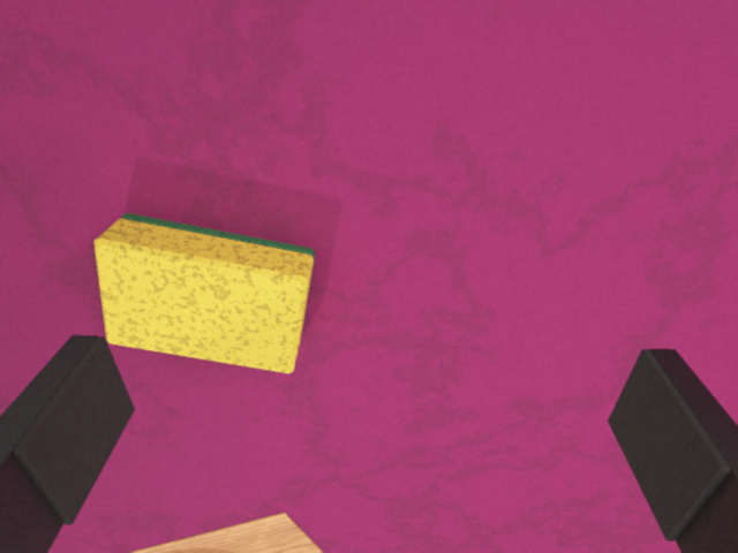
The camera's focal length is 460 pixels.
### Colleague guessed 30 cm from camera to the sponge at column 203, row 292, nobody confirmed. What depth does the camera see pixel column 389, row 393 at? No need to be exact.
About 30 cm from the camera.

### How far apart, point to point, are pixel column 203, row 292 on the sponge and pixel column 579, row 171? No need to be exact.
Estimated: 19 cm.

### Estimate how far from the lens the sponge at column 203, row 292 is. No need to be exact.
Its depth is about 22 cm.

